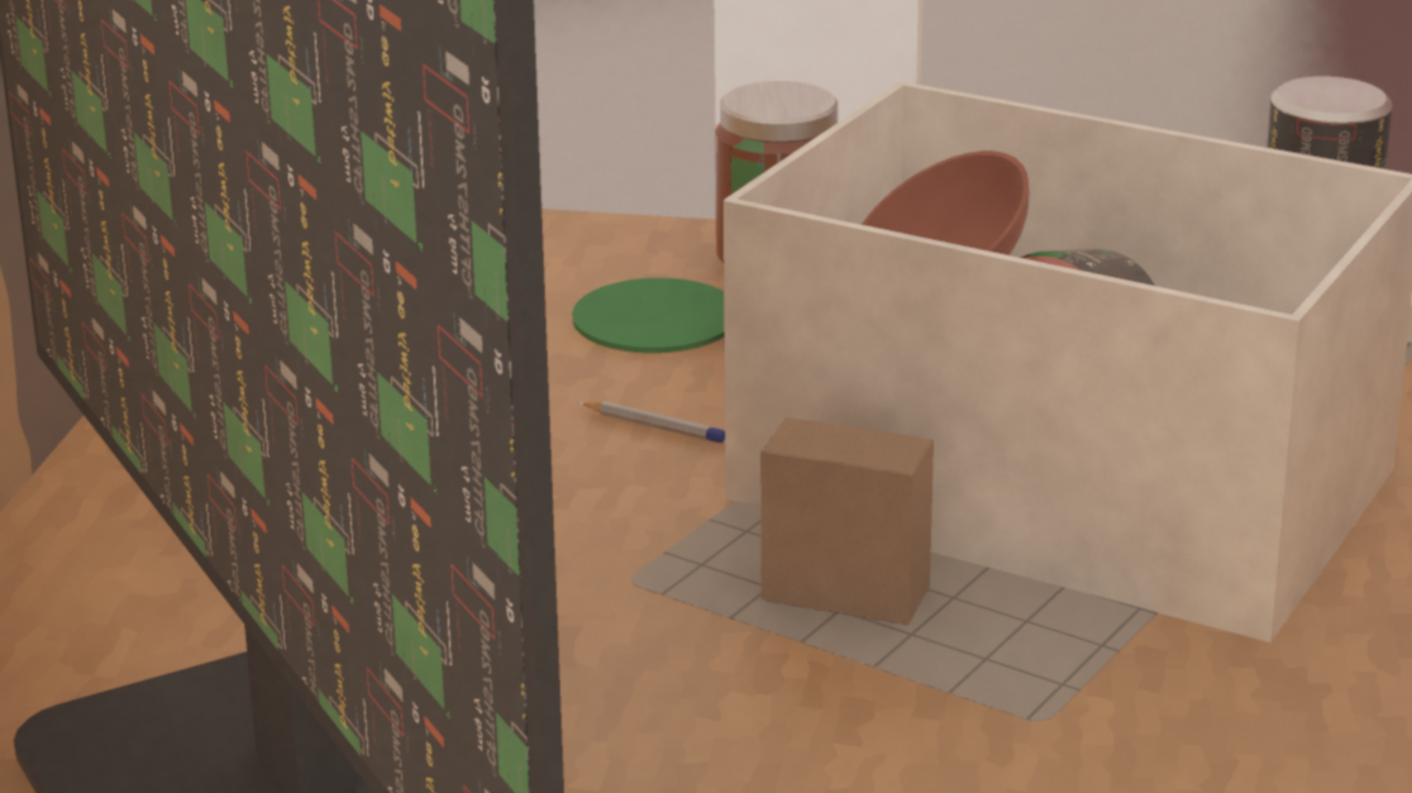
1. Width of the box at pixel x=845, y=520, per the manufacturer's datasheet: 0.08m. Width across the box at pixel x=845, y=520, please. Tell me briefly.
0.08m
